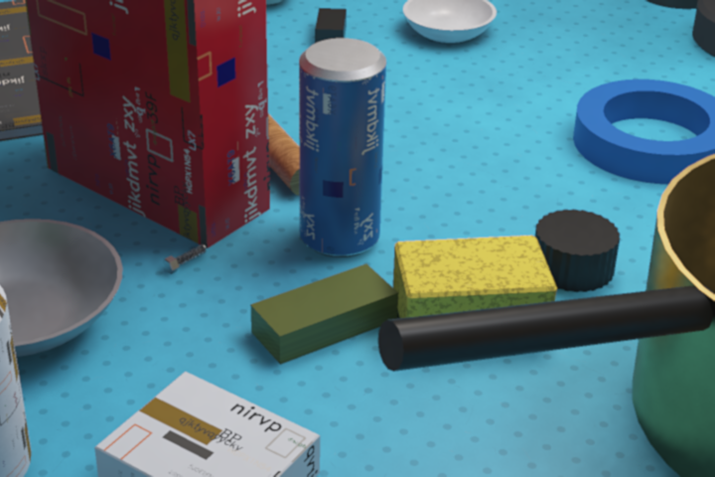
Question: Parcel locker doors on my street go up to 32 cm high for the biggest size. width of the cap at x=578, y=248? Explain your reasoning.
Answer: Depth ≈ 79.8 cm
Edges: (539, 245), (617, 255)
Size in pixels = √((617 − 539)² + (255 − 245)²) = 79 px
Focal length ≈ 1290 px
Real size = depth × size in pixels / focal length = 79.8 × 79 / 1290 = 4.9 cm
